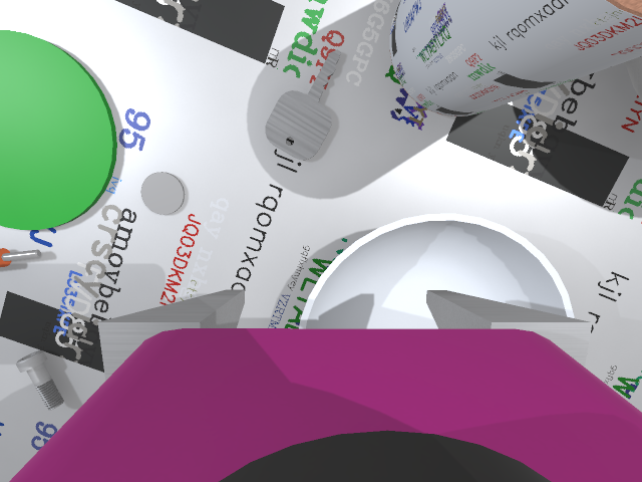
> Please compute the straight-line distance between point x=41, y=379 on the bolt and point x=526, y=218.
26.3 cm
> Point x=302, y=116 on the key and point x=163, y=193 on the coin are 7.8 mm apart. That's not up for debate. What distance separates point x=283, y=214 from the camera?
18.8 cm
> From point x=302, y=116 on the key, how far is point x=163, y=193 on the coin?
Roughly 7.8 cm. The 7.8 mm figure must have the wrong number or unit.
